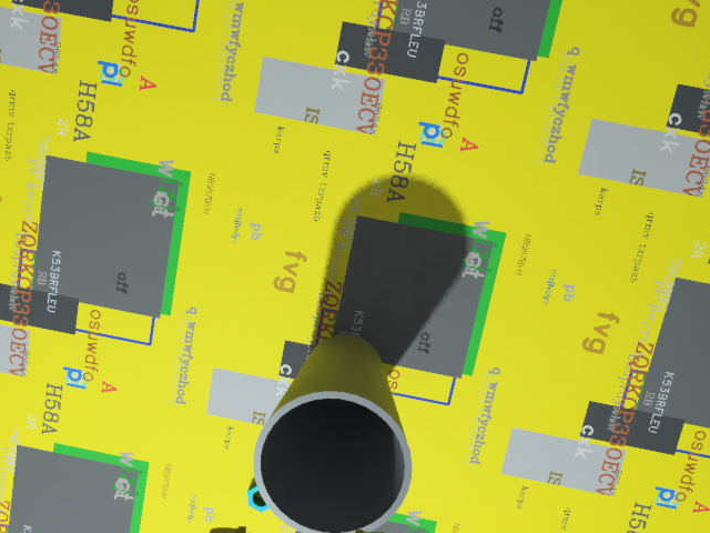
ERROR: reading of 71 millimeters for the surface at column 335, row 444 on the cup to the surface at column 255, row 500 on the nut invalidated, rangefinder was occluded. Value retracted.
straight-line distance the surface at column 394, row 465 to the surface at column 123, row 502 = 206 millimeters
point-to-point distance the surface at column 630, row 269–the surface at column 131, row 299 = 287 millimeters
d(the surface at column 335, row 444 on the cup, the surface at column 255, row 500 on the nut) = 88 millimeters
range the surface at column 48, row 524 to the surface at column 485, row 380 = 290 millimeters
